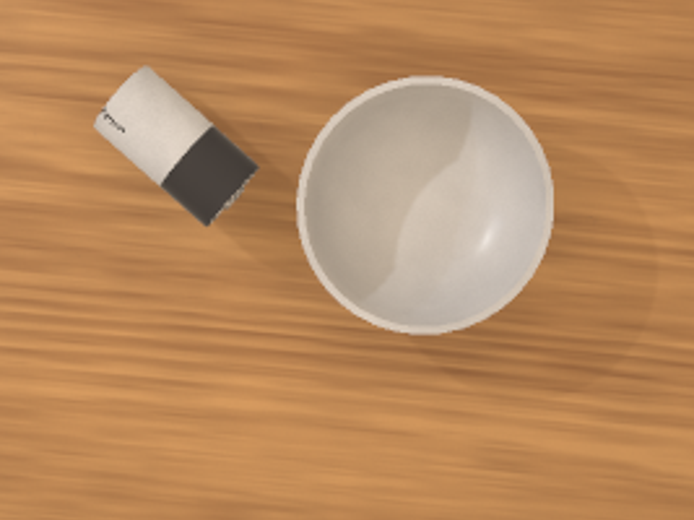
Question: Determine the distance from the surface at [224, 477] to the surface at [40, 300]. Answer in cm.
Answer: 10.9 cm

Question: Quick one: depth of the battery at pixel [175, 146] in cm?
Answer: 42.9 cm

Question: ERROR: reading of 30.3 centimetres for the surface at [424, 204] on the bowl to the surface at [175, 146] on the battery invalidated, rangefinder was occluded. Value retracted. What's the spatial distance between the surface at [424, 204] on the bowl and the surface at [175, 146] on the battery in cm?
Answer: 10.8 cm

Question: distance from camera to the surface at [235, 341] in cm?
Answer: 46.6 cm

